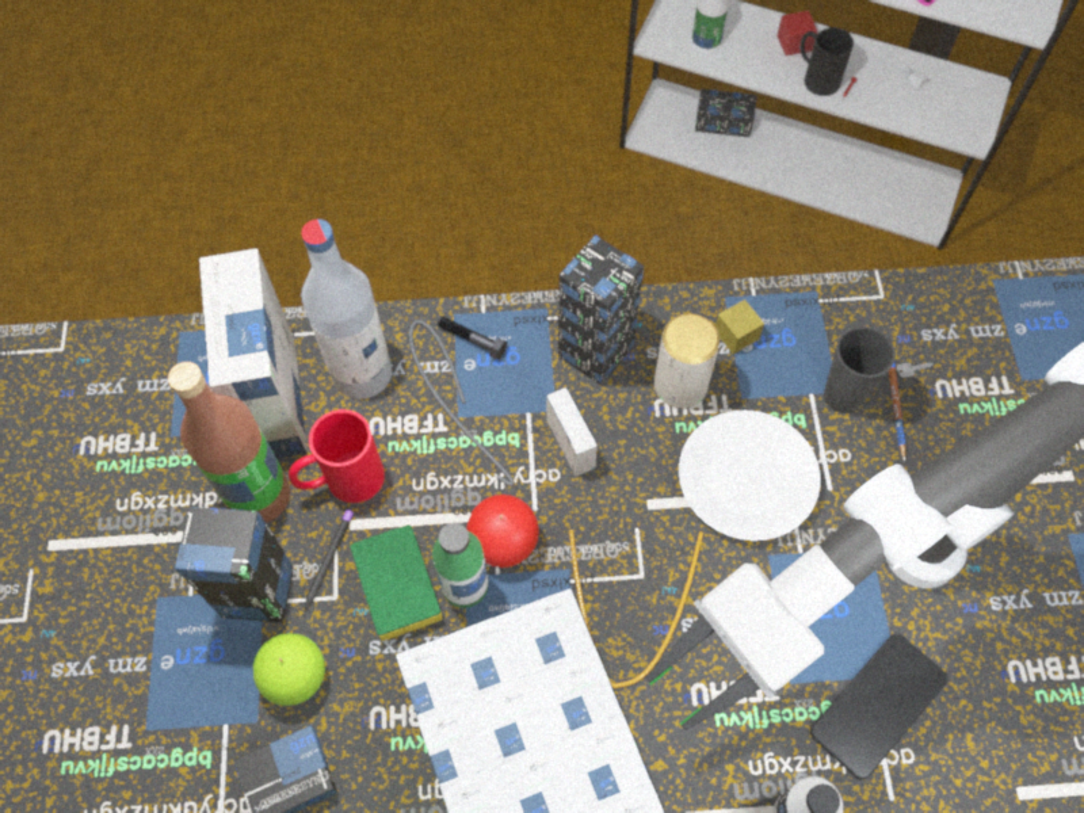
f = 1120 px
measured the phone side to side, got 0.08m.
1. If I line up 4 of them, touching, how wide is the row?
It works out to 0.32m.
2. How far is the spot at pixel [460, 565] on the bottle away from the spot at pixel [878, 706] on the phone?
0.5m
